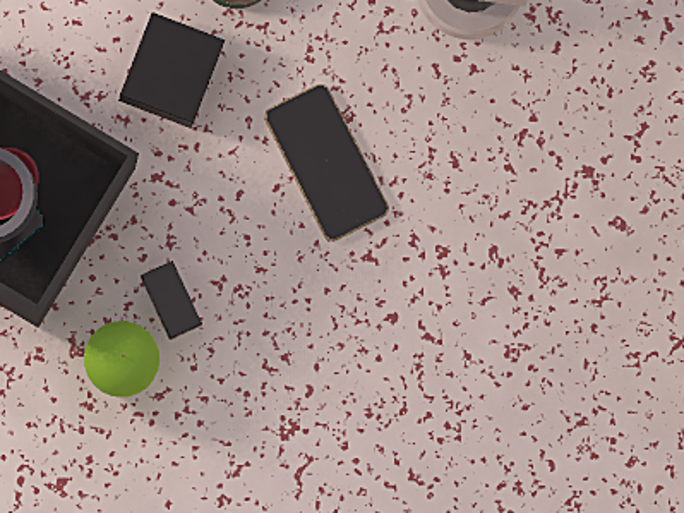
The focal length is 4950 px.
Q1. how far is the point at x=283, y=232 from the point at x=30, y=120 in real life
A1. Roughly 0.3 m

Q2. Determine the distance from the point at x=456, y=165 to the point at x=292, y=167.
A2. Roughly 0.18 m

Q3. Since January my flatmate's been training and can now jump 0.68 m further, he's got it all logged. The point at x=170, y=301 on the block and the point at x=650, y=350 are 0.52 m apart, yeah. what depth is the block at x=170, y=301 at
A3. Roughly 5.28 m

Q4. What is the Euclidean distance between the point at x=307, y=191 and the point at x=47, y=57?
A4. Roughly 0.32 m

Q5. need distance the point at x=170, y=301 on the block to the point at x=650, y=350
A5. 0.52 m

